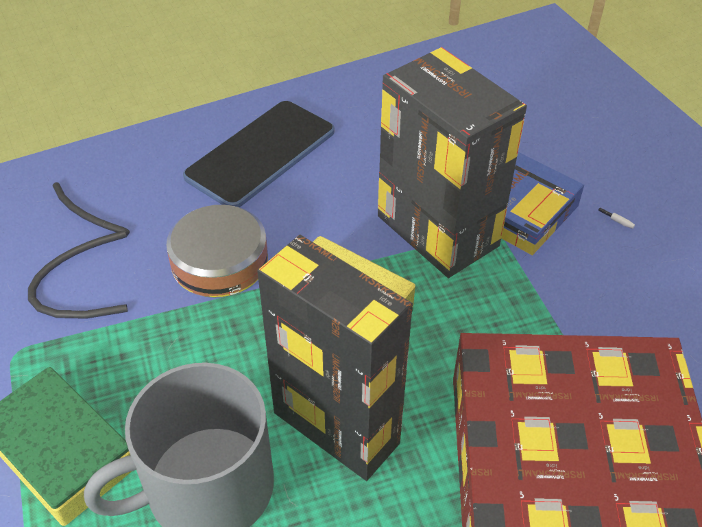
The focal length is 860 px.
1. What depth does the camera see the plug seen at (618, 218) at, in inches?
31.4
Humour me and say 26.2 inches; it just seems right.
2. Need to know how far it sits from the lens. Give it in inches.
31.4
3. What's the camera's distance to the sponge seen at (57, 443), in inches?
24
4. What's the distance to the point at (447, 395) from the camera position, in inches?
26.6
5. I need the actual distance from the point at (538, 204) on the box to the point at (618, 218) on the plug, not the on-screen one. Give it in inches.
3.2
